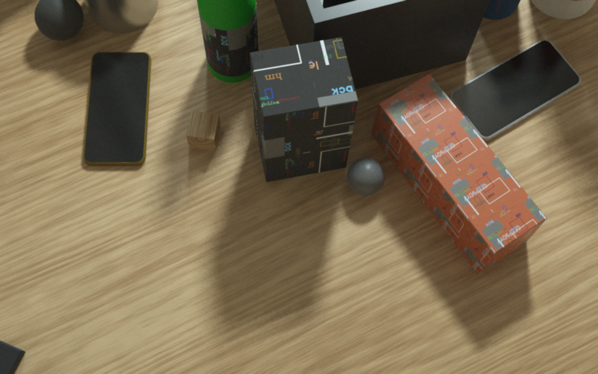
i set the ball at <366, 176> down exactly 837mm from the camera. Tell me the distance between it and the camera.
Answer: It's 837mm.
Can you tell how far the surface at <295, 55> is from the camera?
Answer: The camera is 755mm from the surface at <295, 55>.
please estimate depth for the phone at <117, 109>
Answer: Depth: 892mm.
